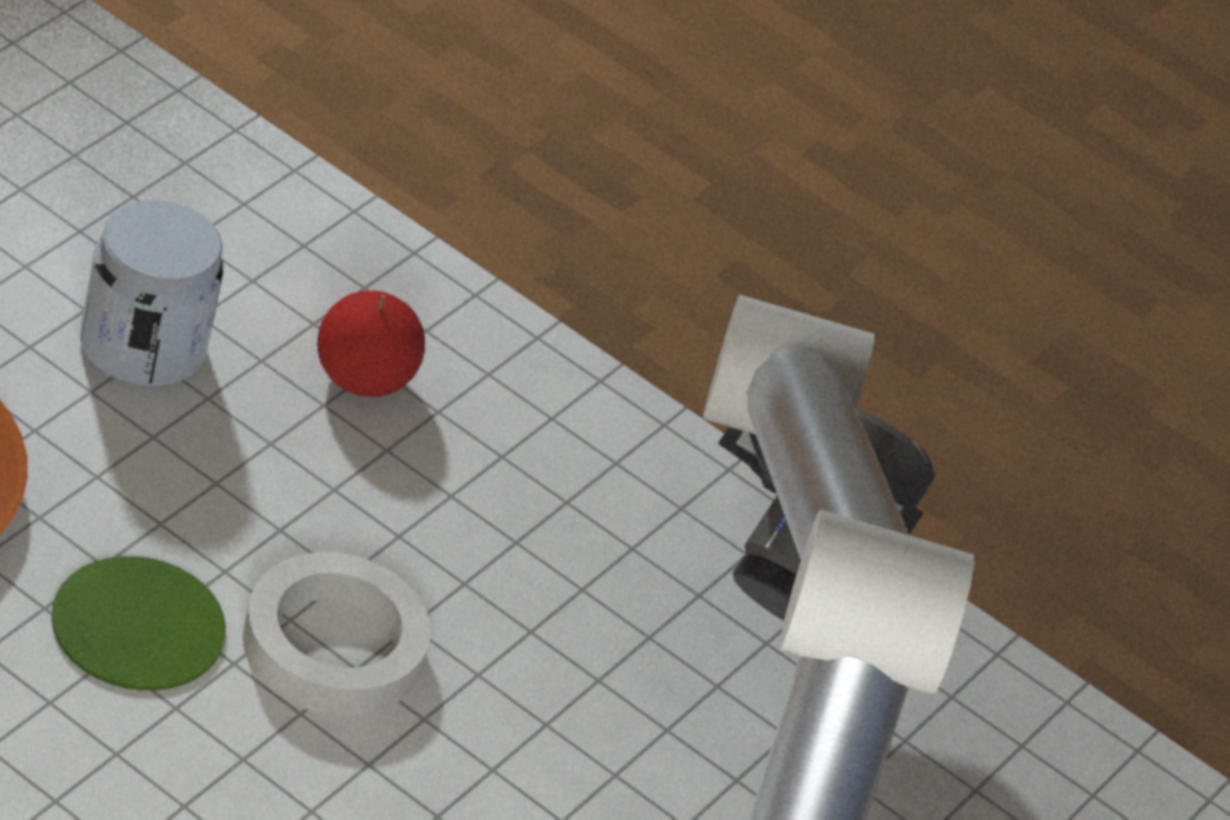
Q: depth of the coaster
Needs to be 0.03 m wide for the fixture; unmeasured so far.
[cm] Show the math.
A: Actual span ≈ 10.4 cm
Opposite edges: (52, 606), (223, 640)
Span in the image = sqrt((223 - 52)^2 + (640 - 606)^2) = 174 px
Focal length ≈ 4300 px
Distance from the camera = focal length * actual span / span in the image = 4300 * 10.4 / 174 = 257.0 cm
